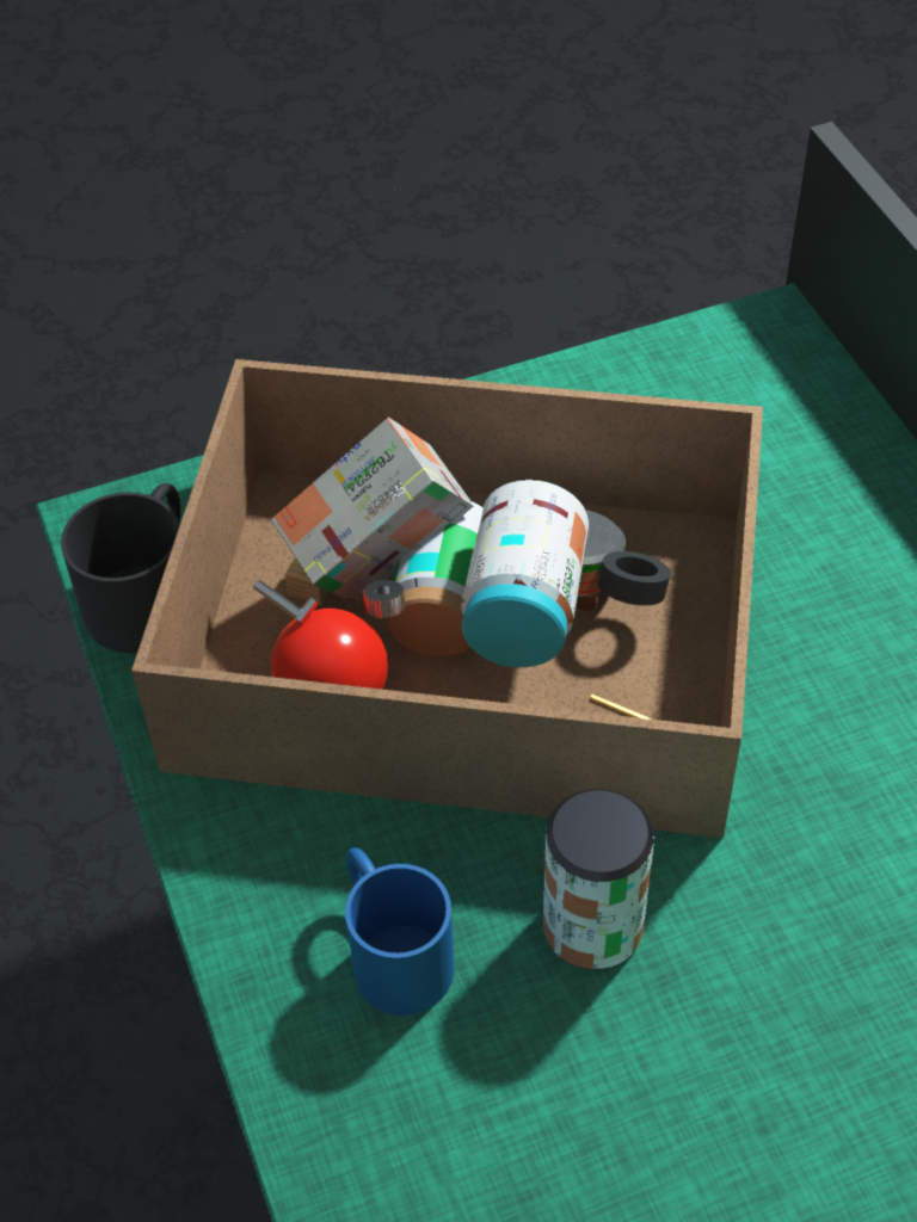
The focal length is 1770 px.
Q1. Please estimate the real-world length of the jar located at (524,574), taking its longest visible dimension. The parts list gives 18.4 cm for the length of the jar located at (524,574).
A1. 18.4 cm.

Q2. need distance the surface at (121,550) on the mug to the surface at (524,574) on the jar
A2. Approx. 49.2 cm.

